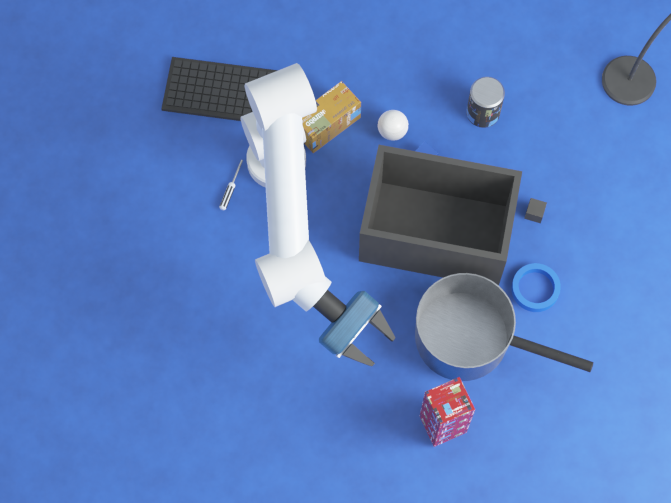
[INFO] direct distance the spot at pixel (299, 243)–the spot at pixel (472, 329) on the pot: 1.7 feet
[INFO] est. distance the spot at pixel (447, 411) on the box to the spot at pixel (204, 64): 3.3 feet
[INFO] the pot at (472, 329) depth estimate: 9.9 feet
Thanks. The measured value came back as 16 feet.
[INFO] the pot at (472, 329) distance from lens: 16 feet
